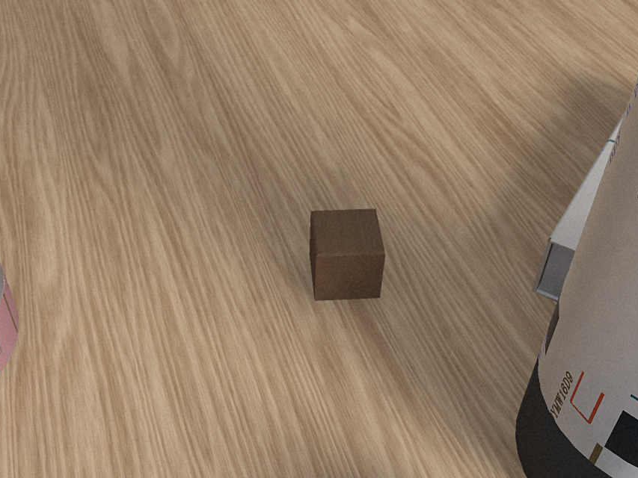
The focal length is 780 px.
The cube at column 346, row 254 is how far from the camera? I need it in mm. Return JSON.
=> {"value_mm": 331}
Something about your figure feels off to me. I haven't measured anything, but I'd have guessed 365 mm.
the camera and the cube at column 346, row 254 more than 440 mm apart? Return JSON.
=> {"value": false}
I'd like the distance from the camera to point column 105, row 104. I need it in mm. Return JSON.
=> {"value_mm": 459}
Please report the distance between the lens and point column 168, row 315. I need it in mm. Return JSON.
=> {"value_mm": 342}
